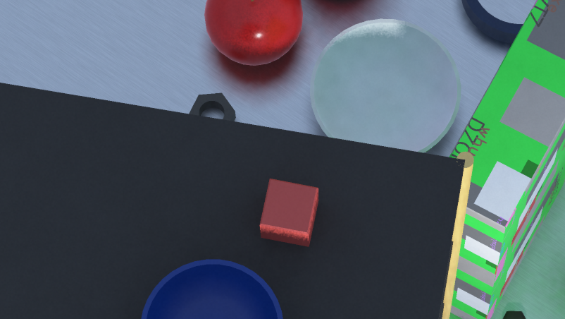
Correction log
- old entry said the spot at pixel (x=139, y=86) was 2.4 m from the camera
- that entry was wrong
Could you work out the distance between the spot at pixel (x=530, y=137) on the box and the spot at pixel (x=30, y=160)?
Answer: Around 0.39 m.
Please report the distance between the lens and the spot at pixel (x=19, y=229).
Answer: Close to 1.61 m.
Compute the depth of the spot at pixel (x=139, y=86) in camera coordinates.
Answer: Close to 2.18 m.
